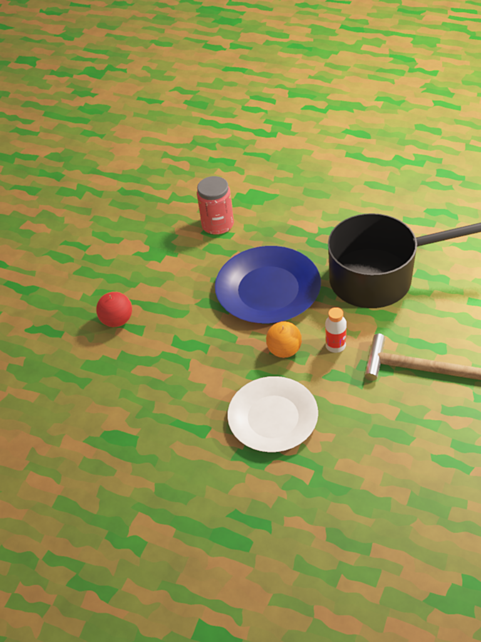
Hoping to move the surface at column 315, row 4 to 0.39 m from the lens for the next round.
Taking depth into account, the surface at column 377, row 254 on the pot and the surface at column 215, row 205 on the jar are 0.41 m apart.
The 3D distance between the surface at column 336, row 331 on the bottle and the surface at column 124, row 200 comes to 0.77 m.
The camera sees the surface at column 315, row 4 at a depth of 2.79 m.
